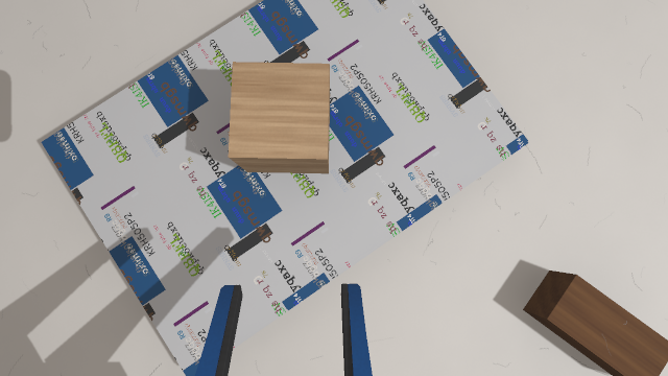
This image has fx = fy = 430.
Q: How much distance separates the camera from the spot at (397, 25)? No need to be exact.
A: approx. 21 cm
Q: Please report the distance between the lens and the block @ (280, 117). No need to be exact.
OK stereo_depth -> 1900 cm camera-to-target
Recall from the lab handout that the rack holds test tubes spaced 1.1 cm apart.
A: It looks closer to 17 cm, so I'd double-check that 1900 cm.
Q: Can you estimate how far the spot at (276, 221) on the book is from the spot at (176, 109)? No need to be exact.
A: approx. 7 cm
